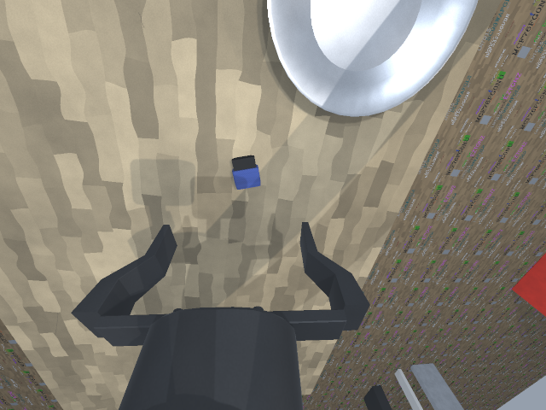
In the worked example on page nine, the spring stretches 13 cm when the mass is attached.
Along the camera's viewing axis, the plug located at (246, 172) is 23 cm out.
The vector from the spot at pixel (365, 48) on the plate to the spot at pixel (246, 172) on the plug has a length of 15 cm.
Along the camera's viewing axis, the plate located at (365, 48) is 20 cm out.
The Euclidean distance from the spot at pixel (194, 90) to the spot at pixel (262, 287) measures 27 cm.
